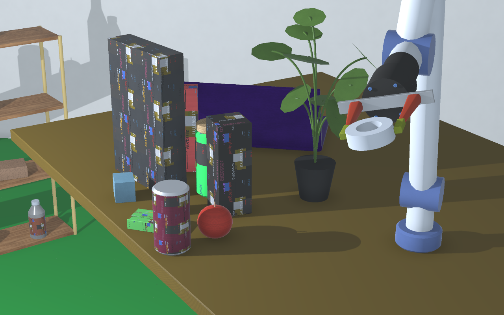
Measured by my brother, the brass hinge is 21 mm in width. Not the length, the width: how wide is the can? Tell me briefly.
Something like 64 mm.
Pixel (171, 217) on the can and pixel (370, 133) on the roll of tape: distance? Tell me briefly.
Around 582 mm, point to point.
